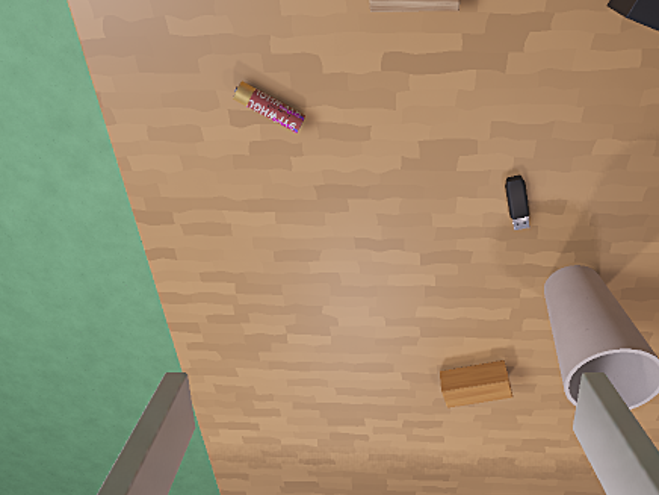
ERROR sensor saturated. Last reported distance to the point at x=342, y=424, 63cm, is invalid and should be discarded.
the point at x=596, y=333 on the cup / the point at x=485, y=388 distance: 15.5cm
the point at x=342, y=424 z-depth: 59cm
